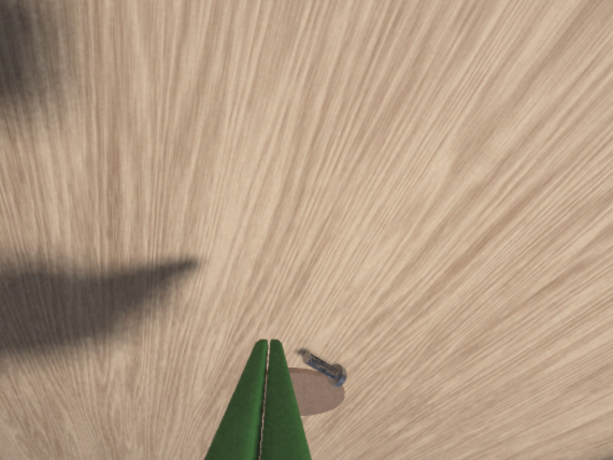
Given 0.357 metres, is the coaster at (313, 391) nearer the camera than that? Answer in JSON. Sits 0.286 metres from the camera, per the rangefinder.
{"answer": true}
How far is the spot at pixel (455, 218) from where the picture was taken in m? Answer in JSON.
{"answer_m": 0.166}
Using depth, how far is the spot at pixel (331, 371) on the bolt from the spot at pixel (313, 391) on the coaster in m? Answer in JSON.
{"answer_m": 0.047}
